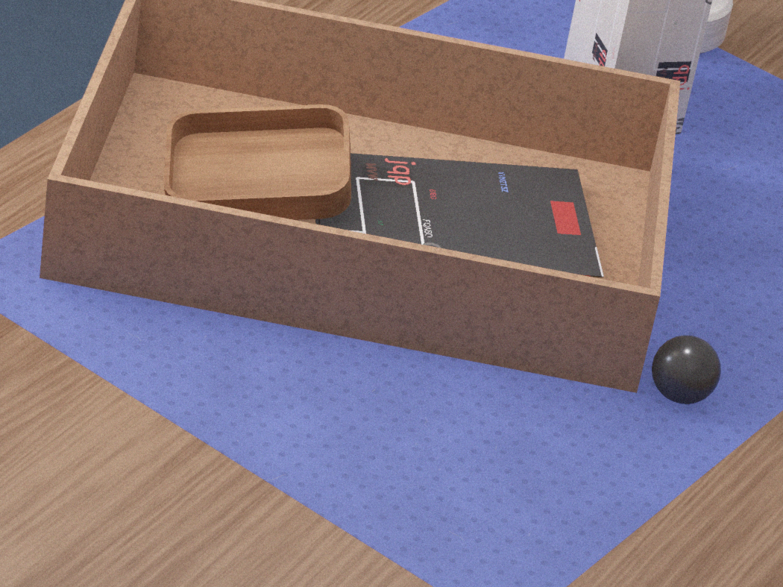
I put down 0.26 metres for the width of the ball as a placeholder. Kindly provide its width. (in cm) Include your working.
Distance from the camera ≈ 171.9 cm
Edge pixels: (655, 354), (716, 385)
Size in the image = √((716 - 655)² + (385 - 354)²) = 68 px
Focal length ≈ 2790 px
Actual size = distance from the camera · size in the image / focal length = 171.9 · 68 / 2790 = 4.2 cm
